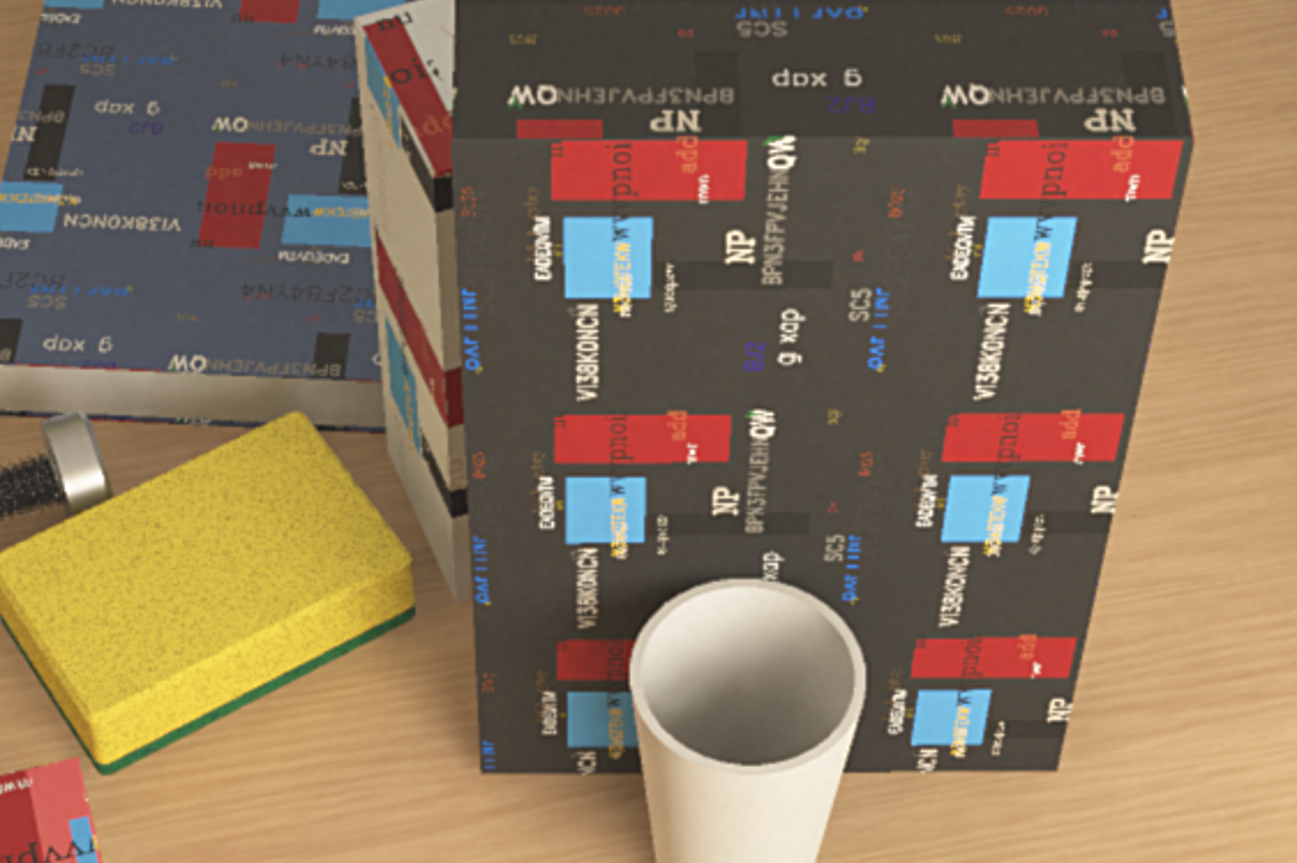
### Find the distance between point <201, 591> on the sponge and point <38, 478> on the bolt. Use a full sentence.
As the crow flies, point <201, 591> on the sponge to point <38, 478> on the bolt is 0.076 m.

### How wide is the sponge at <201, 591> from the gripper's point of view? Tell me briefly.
The width of the sponge at <201, 591> is 0.079 m.

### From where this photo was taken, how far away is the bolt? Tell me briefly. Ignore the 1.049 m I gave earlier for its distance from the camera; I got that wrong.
The bolt sits 1.023 m from the camera.

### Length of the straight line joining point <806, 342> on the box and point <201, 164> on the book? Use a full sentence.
The direct distance between point <806, 342> on the box and point <201, 164> on the book works out to 0.353 m.

